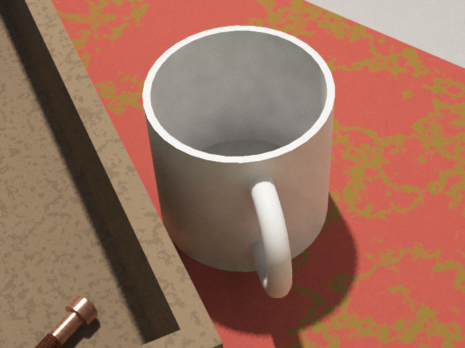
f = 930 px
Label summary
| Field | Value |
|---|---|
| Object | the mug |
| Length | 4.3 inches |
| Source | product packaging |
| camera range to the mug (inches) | 17.9 |
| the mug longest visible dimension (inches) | 4.3 |
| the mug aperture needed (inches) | 3 |
